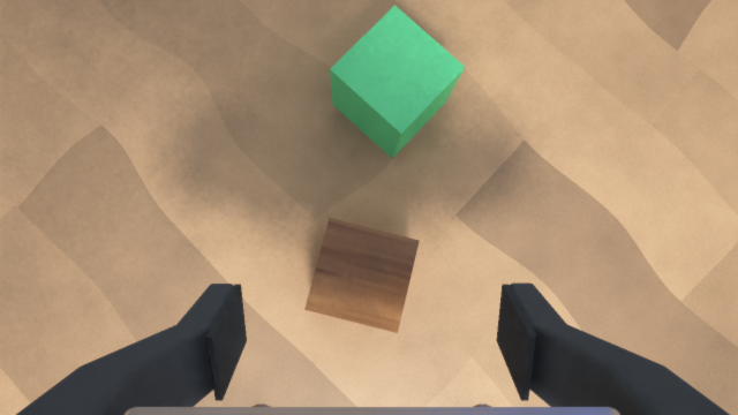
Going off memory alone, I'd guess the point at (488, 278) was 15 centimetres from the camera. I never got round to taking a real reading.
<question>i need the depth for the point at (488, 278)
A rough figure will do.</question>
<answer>20 centimetres</answer>
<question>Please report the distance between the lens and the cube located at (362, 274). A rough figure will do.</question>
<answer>16 centimetres</answer>
